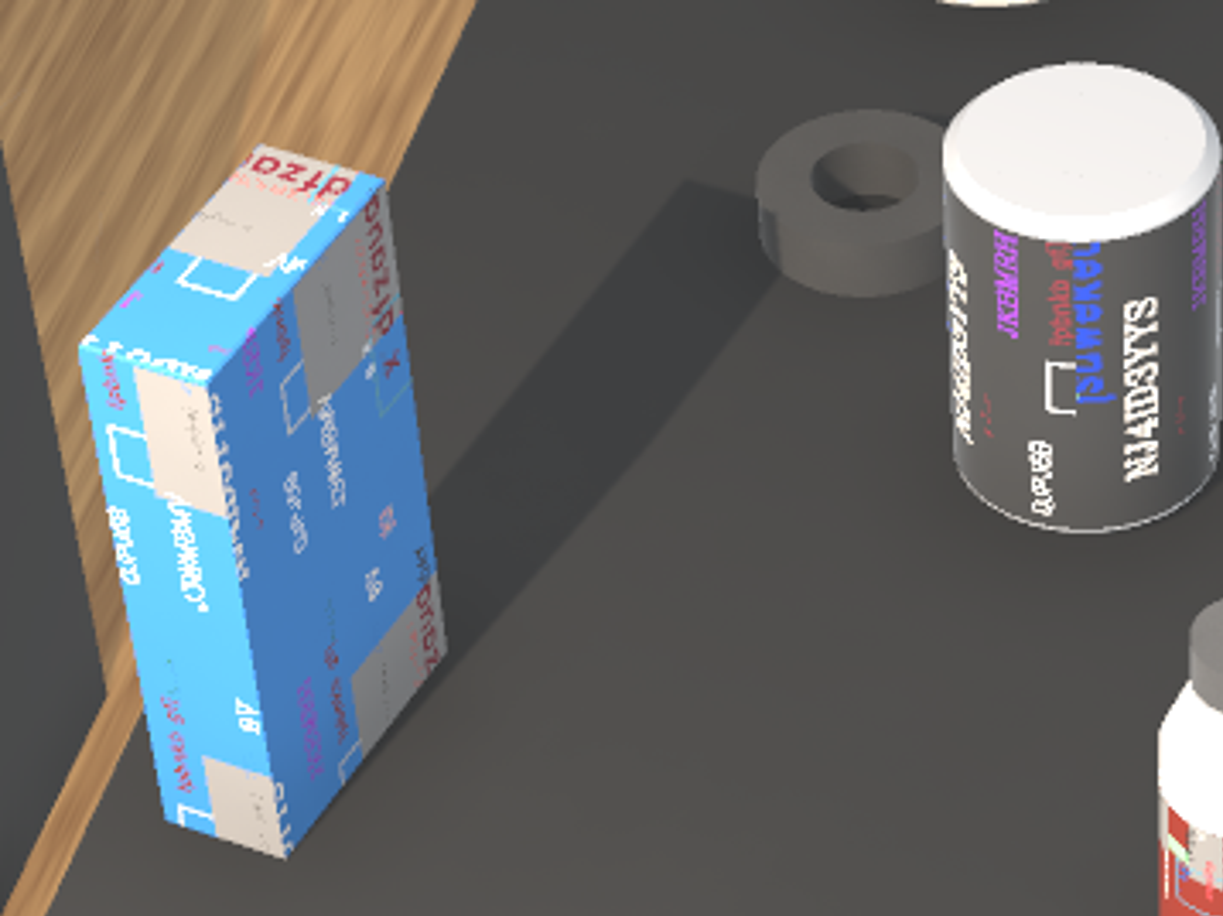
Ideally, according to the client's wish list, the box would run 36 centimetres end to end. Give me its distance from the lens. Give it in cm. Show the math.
Actual size ≈ 17.4 cm
Endpoints: (221, 188), (306, 832)
Size in pixels = √((306 - 221)² + (832 - 188)²) = 650 px
Focal length ≈ 5480 px
Depth = focal length × actual size / size in pixels = 5480 × 17.4 / 650 = 146.7 cm
